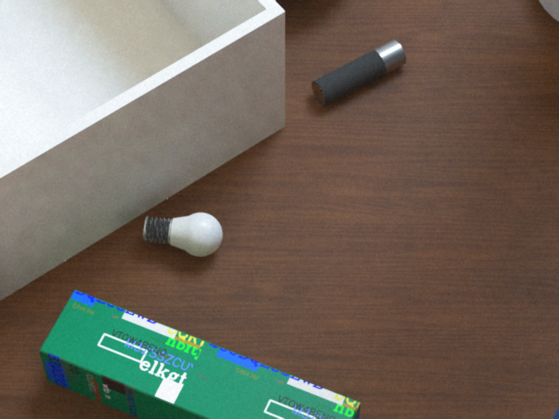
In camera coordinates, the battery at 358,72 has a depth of 1.085 m.
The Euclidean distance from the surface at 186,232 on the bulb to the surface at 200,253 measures 0.016 m.
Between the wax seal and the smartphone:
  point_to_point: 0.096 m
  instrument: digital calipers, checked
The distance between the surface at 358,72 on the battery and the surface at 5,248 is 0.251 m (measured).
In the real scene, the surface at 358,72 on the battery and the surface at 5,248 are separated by 0.251 m, point to point.
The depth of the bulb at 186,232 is 0.946 m.
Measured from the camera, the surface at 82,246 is 0.964 m away.
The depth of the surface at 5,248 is 0.912 m.
